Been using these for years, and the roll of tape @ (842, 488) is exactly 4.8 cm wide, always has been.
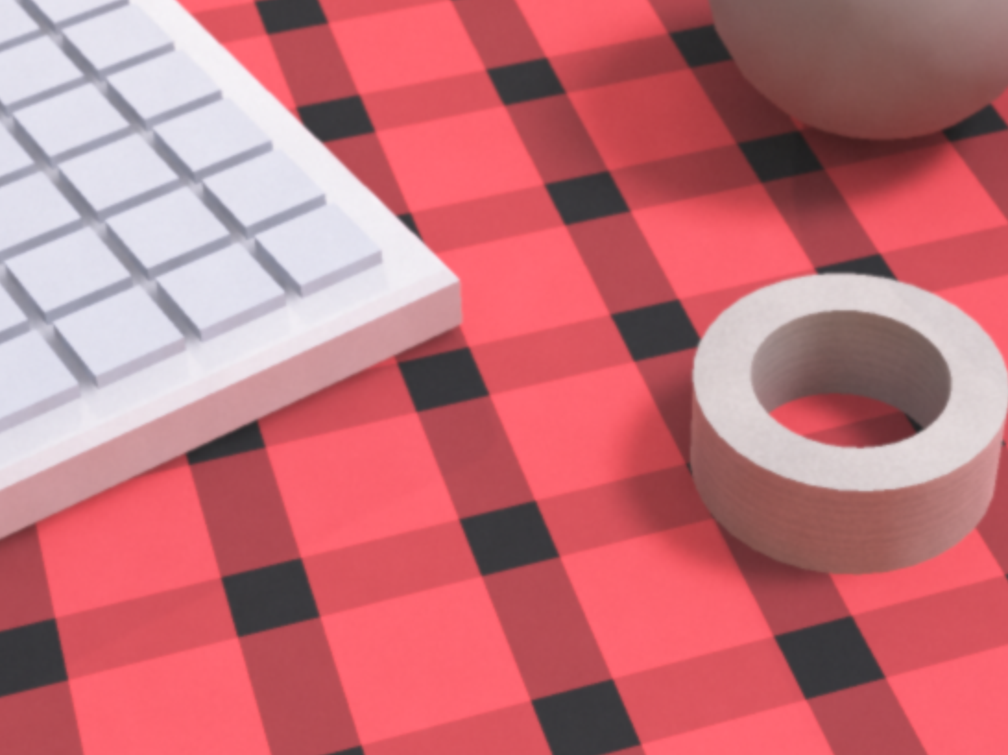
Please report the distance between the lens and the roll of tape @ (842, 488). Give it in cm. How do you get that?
True size = 4.8 cm (from the question)
Endpoints: (692, 413), (1002, 435)
Apparent size = √((1002 − 692)² + (435 − 413)²) = 311 px
Focal length ≈ 2270 px
Depth = focal length × true size / apparent size = 2270 × 4.8 / 311 = 35.0 cm
